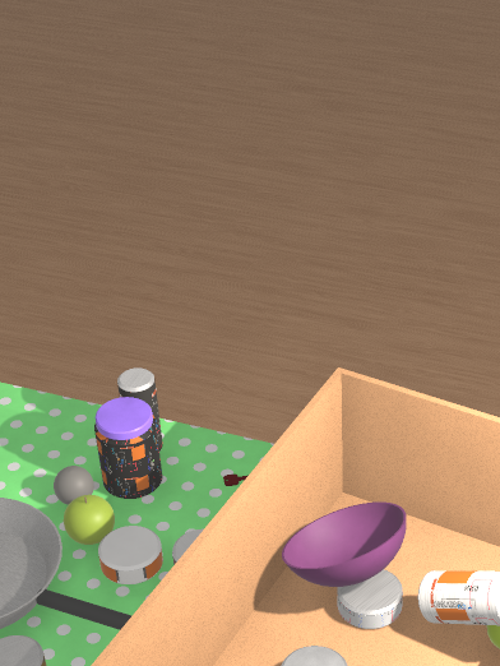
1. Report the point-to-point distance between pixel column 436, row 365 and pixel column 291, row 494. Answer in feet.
5 feet
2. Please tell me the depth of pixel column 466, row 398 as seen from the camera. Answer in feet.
10 feet
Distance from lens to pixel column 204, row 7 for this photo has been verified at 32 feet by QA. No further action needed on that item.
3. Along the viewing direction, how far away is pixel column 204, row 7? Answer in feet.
32 feet
